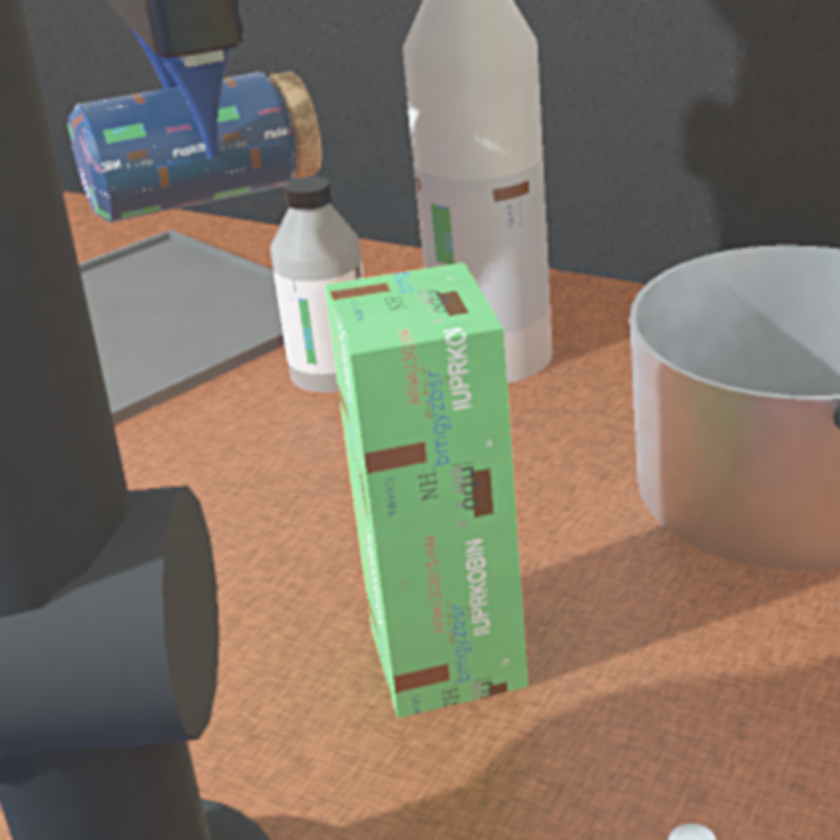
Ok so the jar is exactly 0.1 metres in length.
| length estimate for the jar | 0.1 metres |
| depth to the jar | 0.57 metres |
